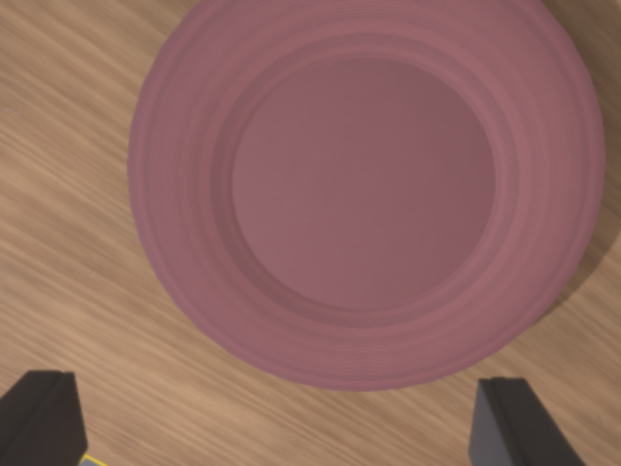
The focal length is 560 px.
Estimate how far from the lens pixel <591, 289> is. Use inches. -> 12.4 in.
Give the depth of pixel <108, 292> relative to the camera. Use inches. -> 13 in.
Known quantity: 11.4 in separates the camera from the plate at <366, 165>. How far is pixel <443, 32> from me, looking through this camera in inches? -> 10.1 in.
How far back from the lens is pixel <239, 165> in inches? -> 11.5 in.
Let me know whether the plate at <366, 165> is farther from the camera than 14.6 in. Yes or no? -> No.
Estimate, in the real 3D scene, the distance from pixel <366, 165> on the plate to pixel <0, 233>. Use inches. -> 8.1 in.
